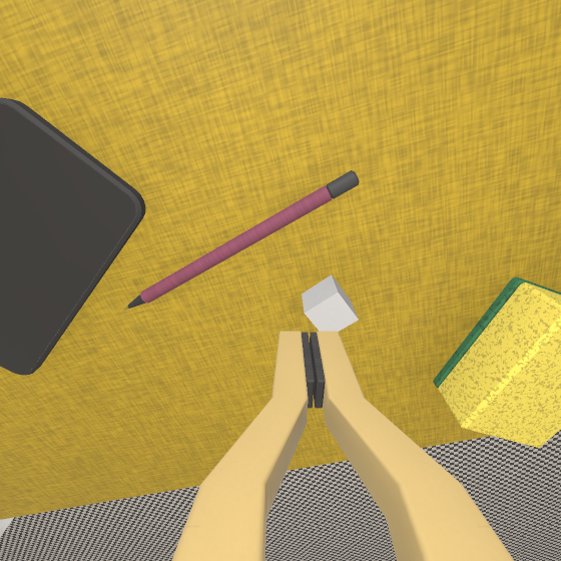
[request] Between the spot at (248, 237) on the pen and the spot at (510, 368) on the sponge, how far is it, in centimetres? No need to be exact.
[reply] about 15cm
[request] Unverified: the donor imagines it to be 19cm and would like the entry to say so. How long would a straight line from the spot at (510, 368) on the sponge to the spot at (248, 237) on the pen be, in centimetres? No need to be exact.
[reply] about 15cm
